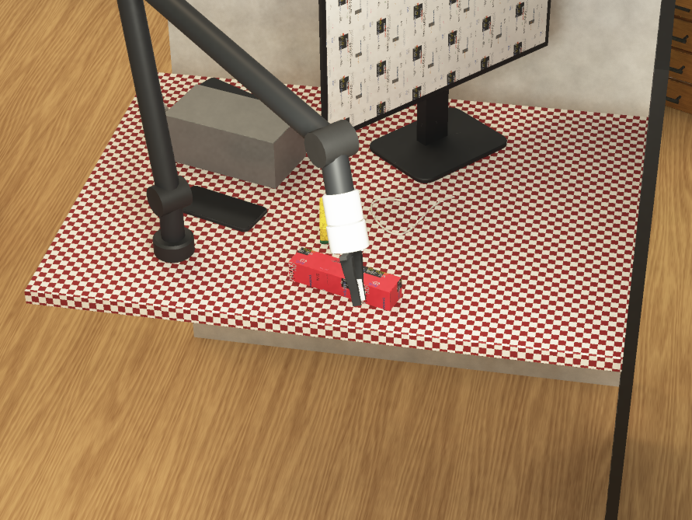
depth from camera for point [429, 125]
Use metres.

Roughly 3.18m.

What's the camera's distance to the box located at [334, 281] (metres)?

That's 2.84m.

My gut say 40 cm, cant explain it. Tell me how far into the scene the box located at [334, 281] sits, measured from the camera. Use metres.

The camera is 2.84m from the box located at [334, 281].

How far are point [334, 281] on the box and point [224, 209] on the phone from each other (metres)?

0.31m or so.

